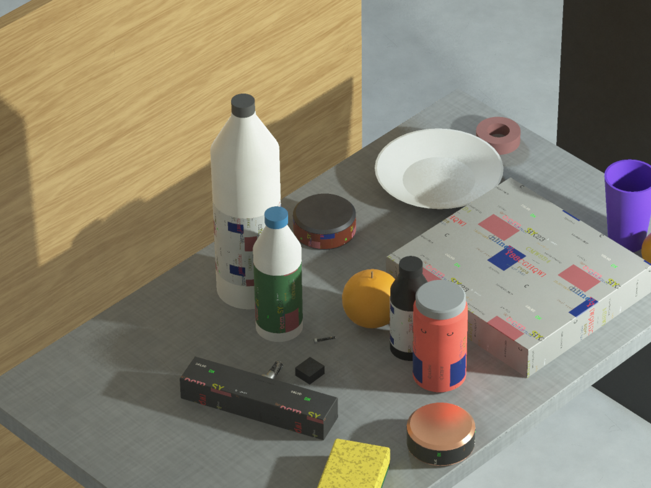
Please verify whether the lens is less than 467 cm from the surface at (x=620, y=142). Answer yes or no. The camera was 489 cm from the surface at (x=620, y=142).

no

